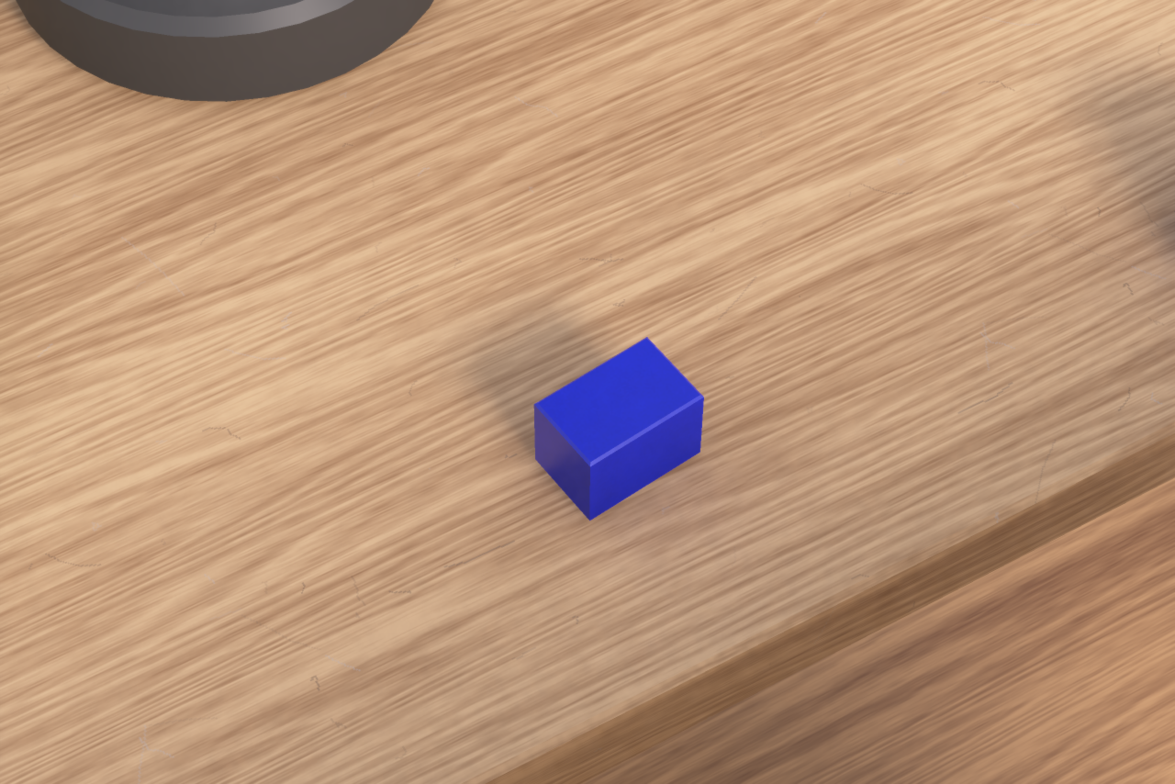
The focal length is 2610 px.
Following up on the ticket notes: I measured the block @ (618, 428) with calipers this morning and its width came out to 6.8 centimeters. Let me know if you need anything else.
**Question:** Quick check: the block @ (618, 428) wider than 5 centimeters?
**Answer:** yes

